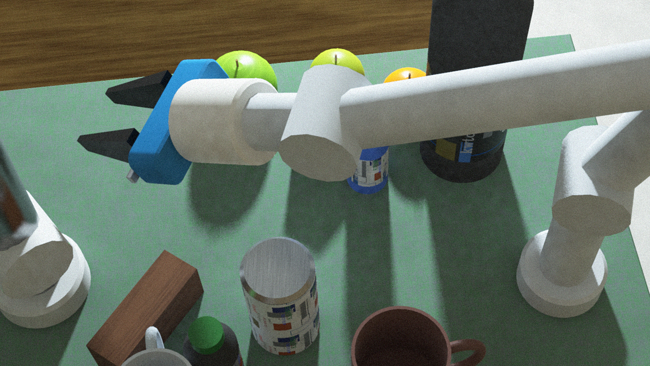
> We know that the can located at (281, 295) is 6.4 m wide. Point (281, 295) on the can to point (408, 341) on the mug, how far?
15 cm.
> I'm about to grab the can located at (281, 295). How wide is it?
About 6.4 cm, going by the photo. Is 6.4 m a typo?
